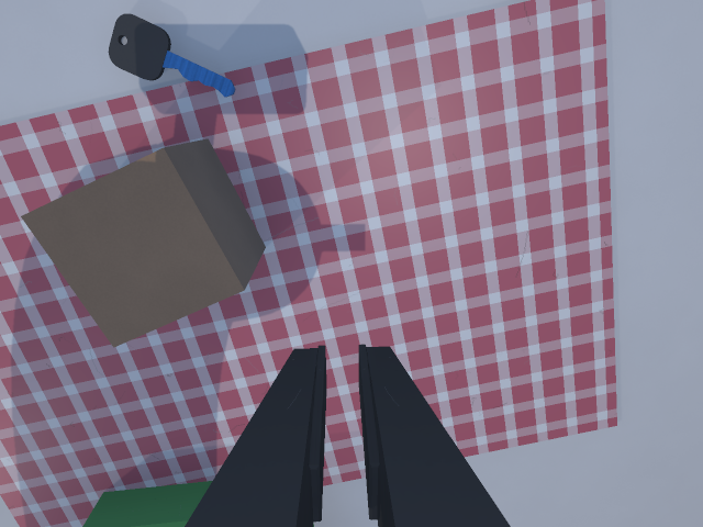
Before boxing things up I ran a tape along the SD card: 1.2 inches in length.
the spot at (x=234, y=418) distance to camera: 10 inches
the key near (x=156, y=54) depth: 8 inches
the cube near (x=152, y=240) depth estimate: 7 inches
